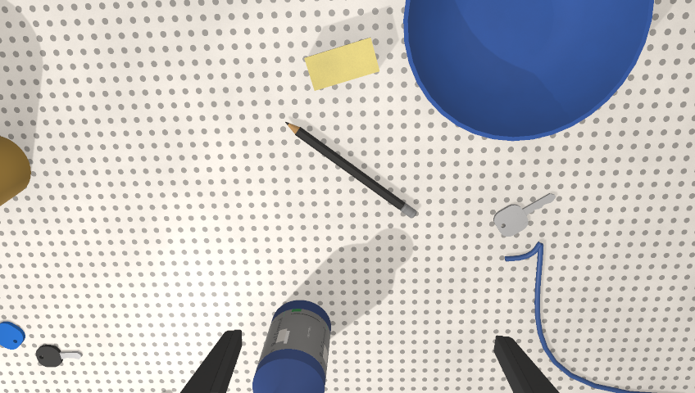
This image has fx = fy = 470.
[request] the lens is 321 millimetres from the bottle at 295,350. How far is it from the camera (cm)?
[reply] 32.1 centimeters.
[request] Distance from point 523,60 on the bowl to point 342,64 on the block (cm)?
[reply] Straight line: 12.1 centimeters.
